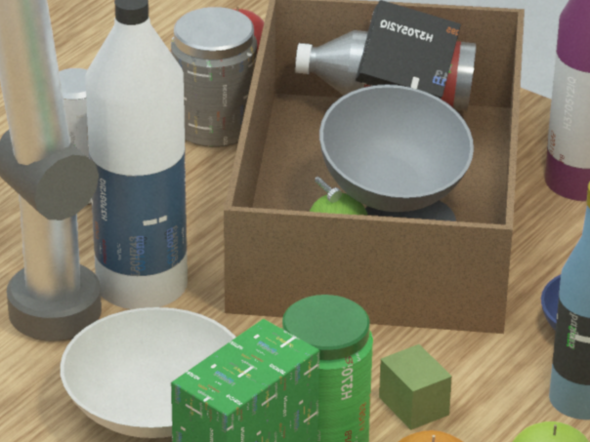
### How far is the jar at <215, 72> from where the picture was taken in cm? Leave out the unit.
239

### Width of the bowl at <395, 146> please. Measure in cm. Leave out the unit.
14

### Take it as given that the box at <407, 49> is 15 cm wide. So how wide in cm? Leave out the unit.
15

